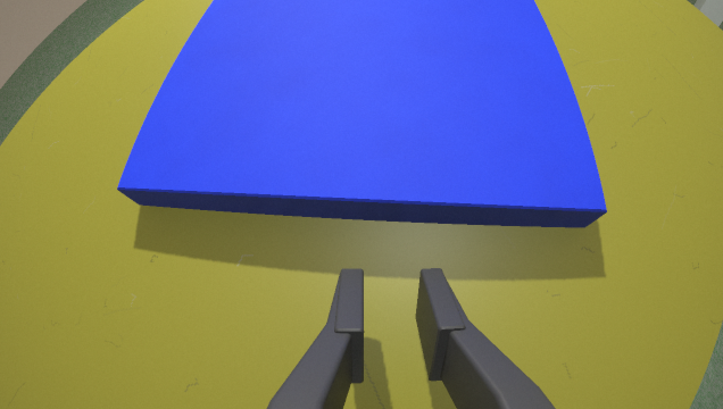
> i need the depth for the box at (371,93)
5 inches
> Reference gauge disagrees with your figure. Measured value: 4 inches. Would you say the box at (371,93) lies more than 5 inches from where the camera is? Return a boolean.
false
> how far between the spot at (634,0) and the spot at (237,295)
12 inches
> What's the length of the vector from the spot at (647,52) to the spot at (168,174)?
10 inches
